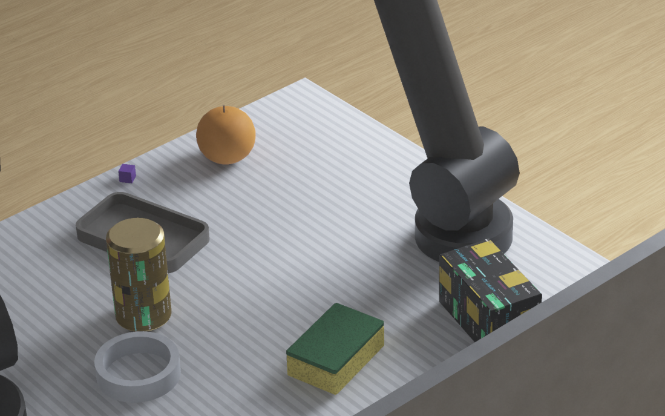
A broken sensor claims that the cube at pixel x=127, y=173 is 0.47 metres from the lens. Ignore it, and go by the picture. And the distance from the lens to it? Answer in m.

2.47 metres

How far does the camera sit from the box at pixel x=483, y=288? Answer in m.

2.17 metres

